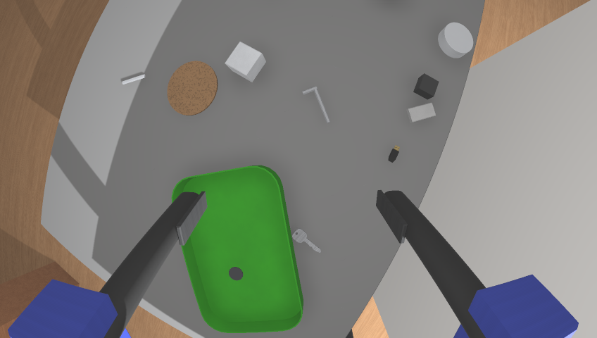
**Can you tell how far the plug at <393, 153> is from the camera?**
0.408 metres or so.

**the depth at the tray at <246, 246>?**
That's 0.433 metres.

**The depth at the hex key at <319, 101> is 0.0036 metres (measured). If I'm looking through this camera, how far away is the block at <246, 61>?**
The block at <246, 61> sits about 0.381 metres away.

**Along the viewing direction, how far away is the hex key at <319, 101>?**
About 0.413 metres, going by the photo. Is 0.0036 metres a typo?

